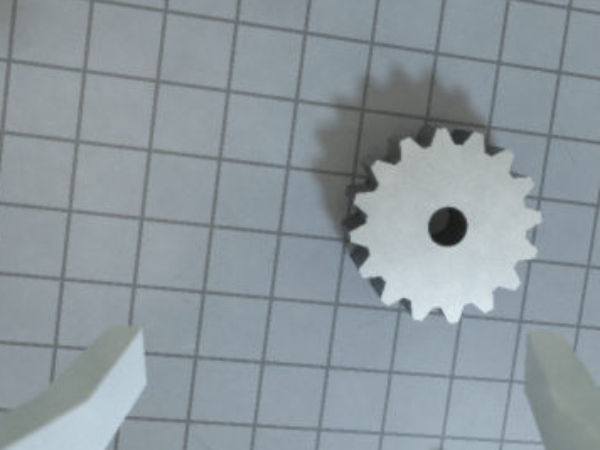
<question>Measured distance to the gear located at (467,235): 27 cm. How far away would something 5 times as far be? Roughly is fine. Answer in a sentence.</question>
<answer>That comes to 135 cm.</answer>
